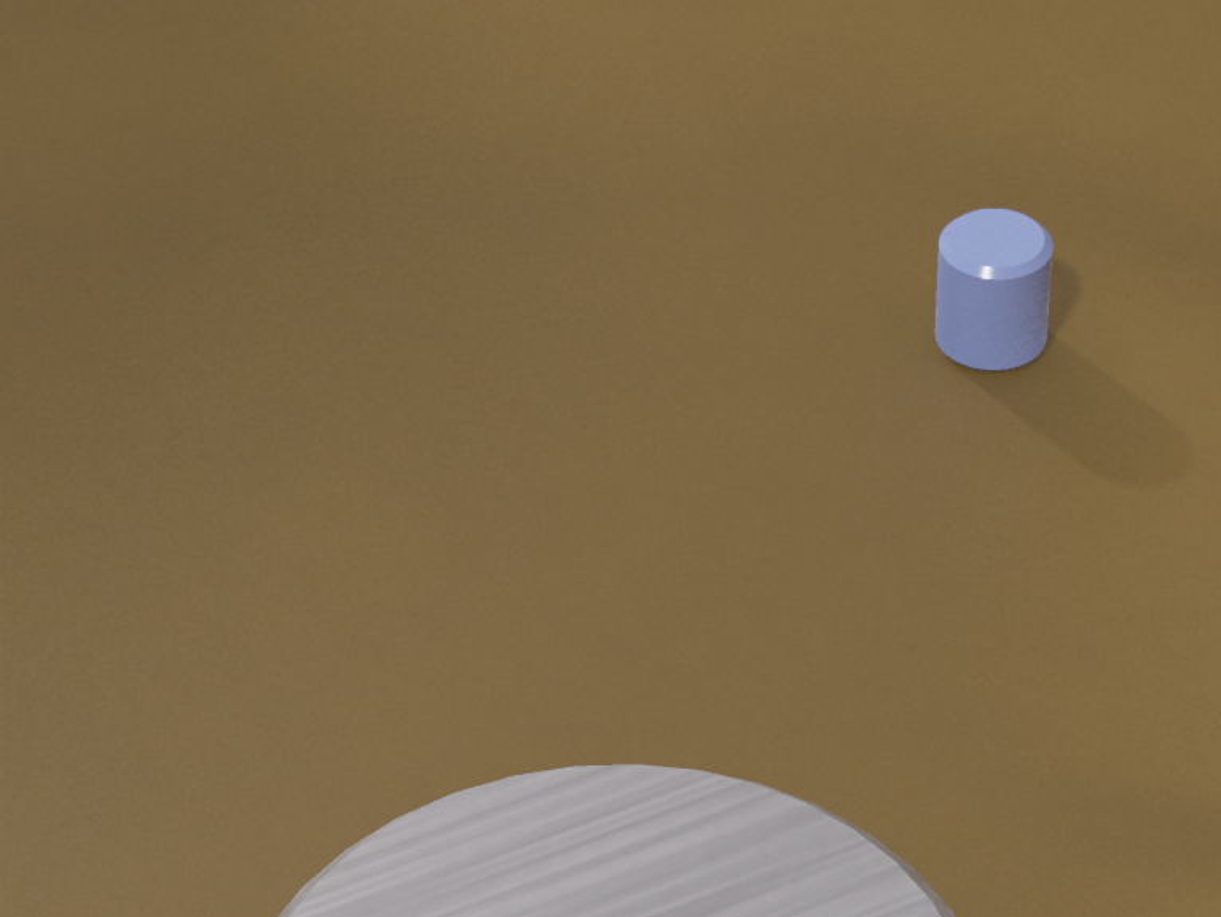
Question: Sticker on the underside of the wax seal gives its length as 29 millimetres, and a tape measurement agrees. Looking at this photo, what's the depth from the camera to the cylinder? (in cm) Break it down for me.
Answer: True size ~ 2.6 cm
Opposite edges: (988, 370), (998, 210)
Size in pixels = sqrt((998 - 988)**2 + (370 - 210)**2) = 160 px
Focal length ~ 3810 px
Distance from the camera = focal length * true size / size in pixels = 3810 * 2.6 / 160 = 61.9 cm
